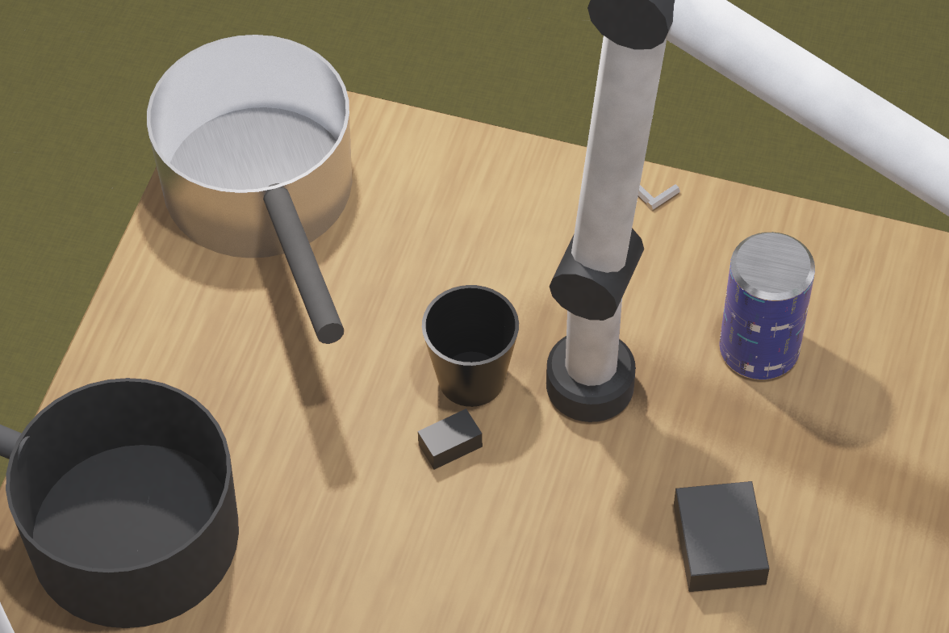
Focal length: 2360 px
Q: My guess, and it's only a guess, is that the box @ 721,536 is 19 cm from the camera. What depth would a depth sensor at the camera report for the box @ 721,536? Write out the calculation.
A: Actual size ~ 6.4 cm
Edges: (680, 543), (761, 529)
Size in pixels = sqrt((761 - 680)**2 + (543 - 529)**2) = 82 px
Depth = focal length * actual size / size in pixels = 2360 * 6.4 / 82 = 184.2 cm
